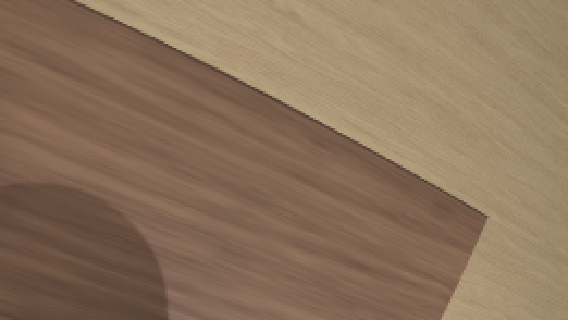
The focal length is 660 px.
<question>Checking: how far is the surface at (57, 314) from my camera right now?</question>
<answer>approximately 32.9 cm</answer>
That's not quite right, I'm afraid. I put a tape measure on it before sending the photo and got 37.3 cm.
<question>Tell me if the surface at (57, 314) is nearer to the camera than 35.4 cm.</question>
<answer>no</answer>
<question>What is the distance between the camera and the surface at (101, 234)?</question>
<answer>approximately 37.8 cm</answer>
